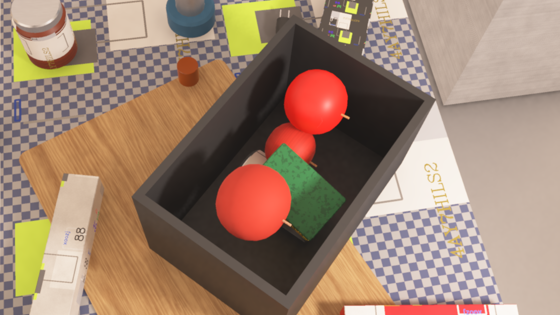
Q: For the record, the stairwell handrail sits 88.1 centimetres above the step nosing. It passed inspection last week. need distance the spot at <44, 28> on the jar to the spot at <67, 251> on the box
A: Approximately 30.1 centimetres.
